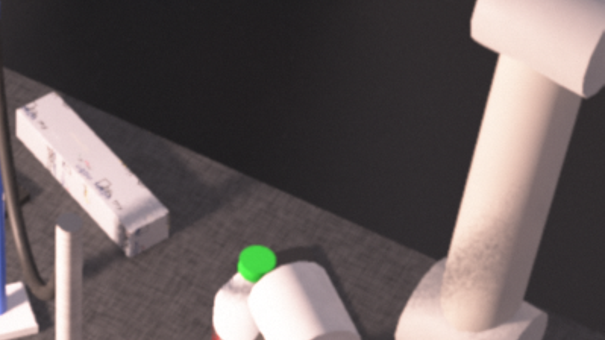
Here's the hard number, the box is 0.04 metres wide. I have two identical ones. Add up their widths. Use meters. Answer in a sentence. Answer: It works out to 0.08 metres.
